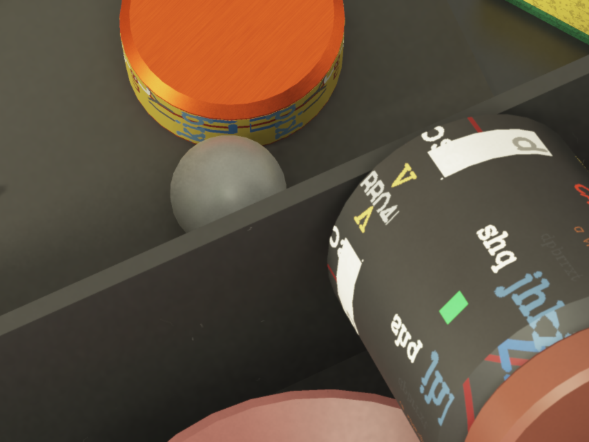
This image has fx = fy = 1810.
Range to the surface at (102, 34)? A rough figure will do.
72 centimetres.

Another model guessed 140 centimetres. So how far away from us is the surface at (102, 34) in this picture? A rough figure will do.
72 centimetres.

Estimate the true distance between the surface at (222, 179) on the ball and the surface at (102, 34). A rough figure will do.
10 centimetres.

